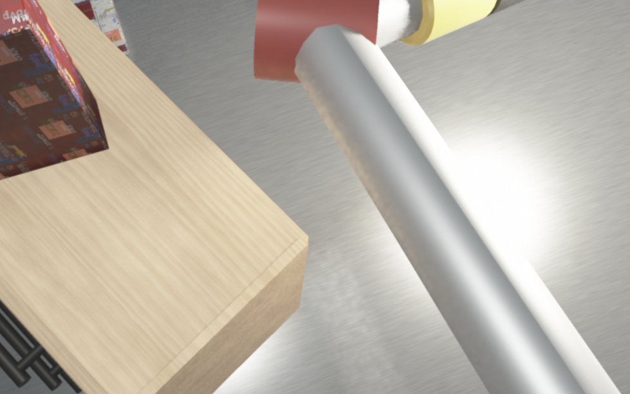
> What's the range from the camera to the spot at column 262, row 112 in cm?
96.5 centimetres.
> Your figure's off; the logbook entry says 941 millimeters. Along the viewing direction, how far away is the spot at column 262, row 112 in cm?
94.1 centimetres.
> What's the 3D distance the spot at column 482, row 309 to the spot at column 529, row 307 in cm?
2.2 centimetres.
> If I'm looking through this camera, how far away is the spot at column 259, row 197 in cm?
56.3 centimetres.
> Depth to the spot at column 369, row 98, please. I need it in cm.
49.8 centimetres.
